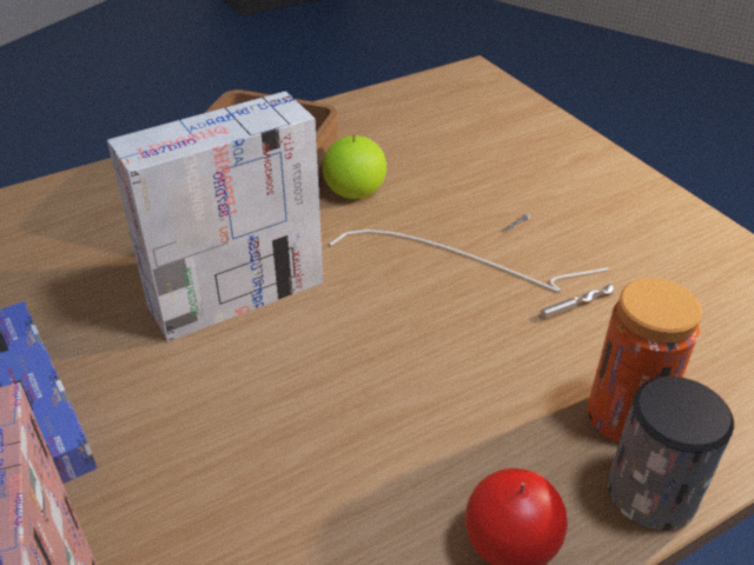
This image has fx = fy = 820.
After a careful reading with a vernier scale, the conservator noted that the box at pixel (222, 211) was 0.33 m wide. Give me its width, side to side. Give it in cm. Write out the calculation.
True size = 33.0 cm (given)
No estimate is needed, so the answer is 33.0 cm.
